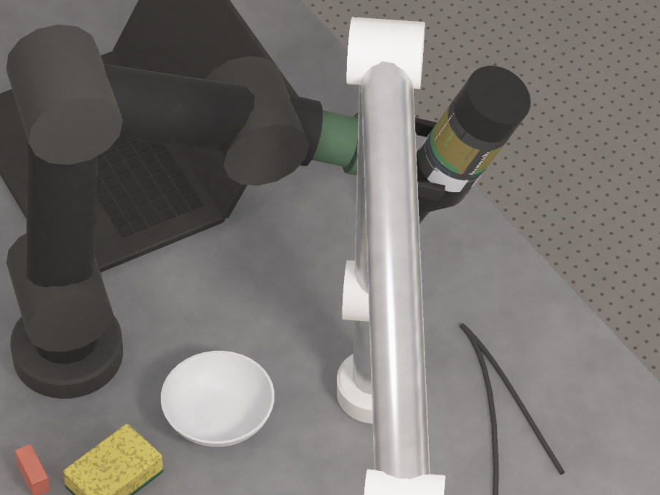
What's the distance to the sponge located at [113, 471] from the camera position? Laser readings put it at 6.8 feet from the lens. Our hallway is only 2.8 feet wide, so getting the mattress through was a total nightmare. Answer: 6.8 feet.
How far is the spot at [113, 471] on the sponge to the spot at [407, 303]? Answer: ~1.4 feet.
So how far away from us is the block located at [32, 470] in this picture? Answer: ~6.8 feet.
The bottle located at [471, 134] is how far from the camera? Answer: ~6.7 feet.
